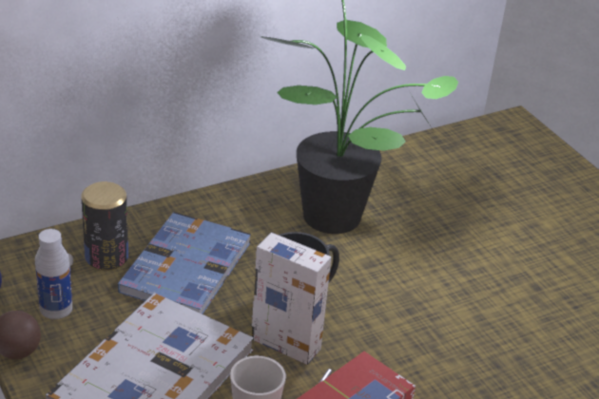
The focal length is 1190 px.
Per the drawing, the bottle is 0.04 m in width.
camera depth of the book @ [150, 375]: 1.34 m
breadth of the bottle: 0.04 m
